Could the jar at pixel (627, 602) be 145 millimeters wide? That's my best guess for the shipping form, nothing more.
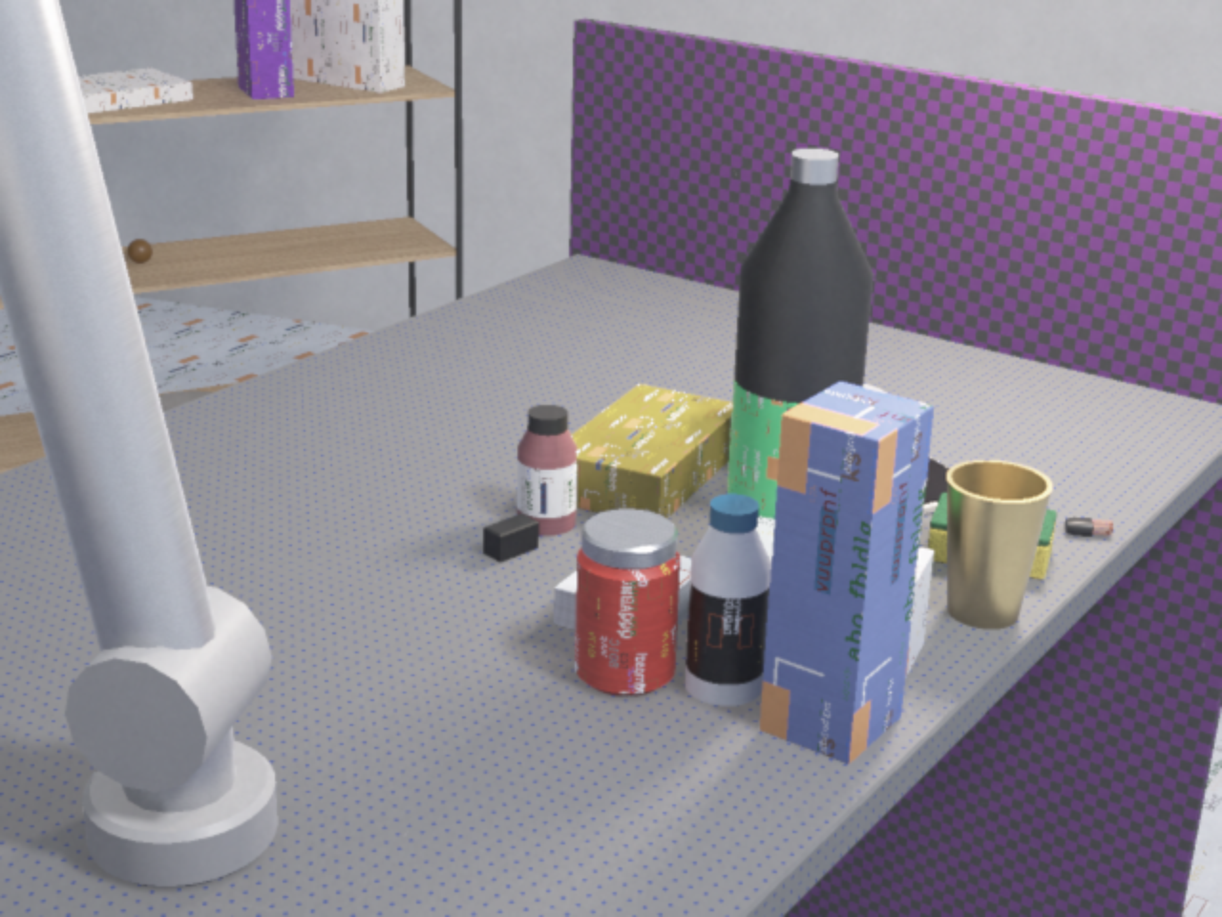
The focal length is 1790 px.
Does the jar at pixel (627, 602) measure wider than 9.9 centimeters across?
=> No.
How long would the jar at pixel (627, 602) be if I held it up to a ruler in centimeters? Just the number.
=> 11.6
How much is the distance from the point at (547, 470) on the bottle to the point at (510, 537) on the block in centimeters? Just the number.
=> 6
